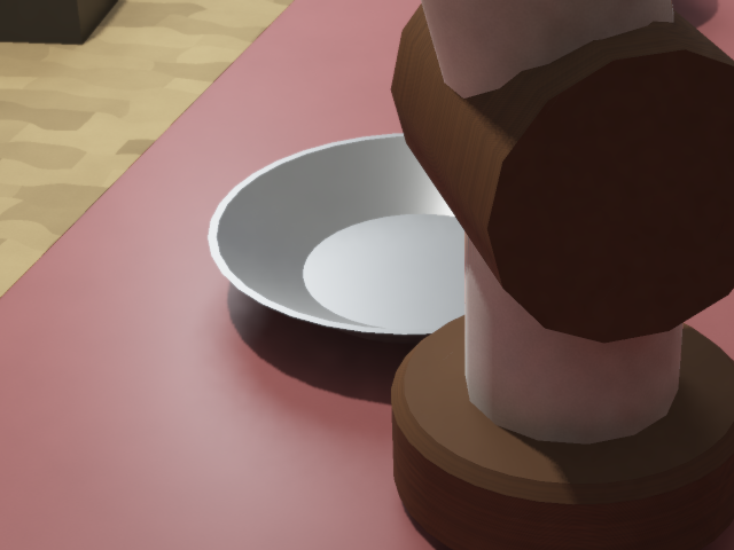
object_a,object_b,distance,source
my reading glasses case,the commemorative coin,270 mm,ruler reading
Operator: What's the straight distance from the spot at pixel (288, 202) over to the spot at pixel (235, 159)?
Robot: Straight line: 75 mm.
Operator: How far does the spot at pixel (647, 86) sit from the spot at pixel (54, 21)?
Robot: Roughly 487 mm in a straight line.
